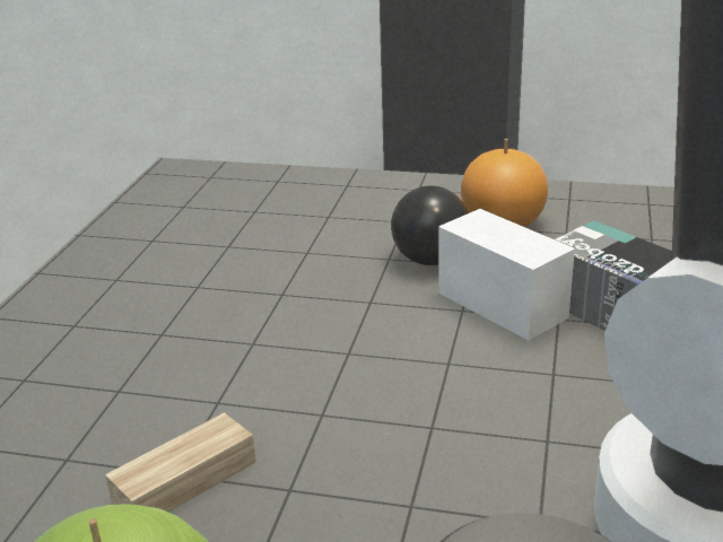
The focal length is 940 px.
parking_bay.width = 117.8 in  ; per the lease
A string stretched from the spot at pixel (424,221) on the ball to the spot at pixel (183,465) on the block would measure 9.3 in.
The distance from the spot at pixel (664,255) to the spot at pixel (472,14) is 55.3 in.
